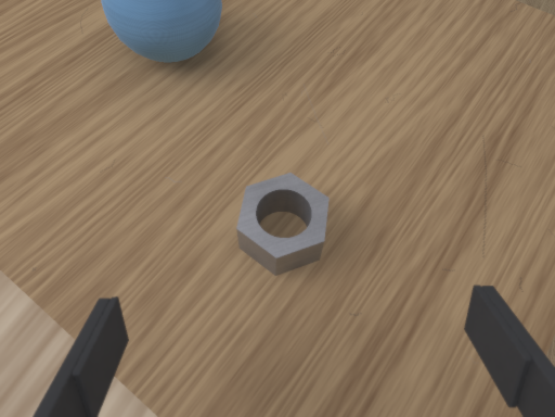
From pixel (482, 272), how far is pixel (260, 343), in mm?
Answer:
Around 108 mm.
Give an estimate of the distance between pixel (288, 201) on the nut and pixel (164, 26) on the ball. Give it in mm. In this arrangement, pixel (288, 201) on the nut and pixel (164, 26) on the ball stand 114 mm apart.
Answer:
114 mm.
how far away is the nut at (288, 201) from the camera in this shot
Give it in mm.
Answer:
Around 208 mm.
